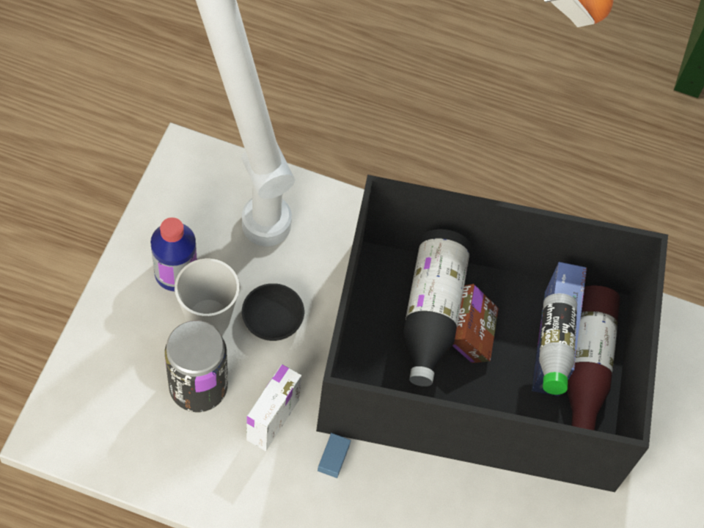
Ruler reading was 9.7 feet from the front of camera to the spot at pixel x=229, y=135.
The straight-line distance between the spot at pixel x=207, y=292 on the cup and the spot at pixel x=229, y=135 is 3.5 feet.
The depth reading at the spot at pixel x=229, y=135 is 9.7 feet.
